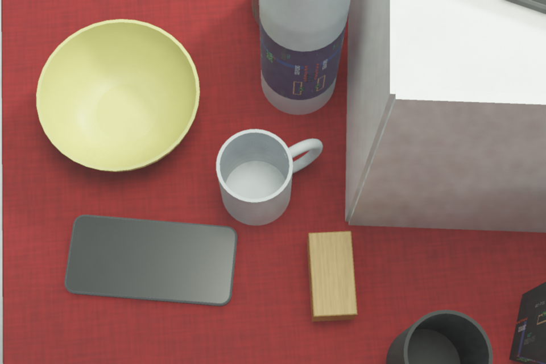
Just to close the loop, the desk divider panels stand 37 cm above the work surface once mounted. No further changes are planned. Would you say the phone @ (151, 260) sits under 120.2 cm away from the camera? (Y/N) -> Y
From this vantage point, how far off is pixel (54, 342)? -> 80.2 cm
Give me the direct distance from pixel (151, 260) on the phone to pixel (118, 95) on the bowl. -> 17.6 cm
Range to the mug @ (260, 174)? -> 84.5 cm
